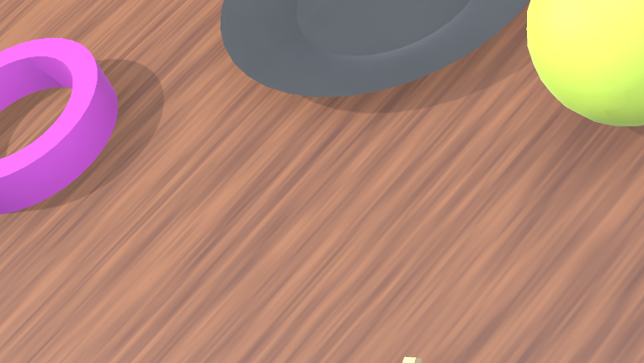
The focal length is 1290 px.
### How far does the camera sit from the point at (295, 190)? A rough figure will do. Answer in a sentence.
It's 59 cm away.

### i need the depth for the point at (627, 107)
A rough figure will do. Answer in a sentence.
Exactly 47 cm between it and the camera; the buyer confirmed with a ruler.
It's 47 cm away.

